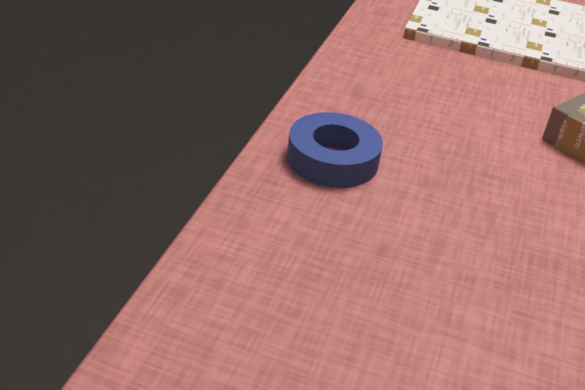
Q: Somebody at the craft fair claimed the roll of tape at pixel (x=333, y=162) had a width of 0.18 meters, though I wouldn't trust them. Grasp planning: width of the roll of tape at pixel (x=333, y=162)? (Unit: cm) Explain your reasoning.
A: Distance ≈ 51.7 cm
Edge pixels: (288, 142), (380, 157)
Size in pixels = √((380 − 288)² + (157 − 142)²) = 93 px
Focal length ≈ 780 px
Actual size = distance × size in pixels / focal length = 51.7 × 93 / 780 = 6.2 cm
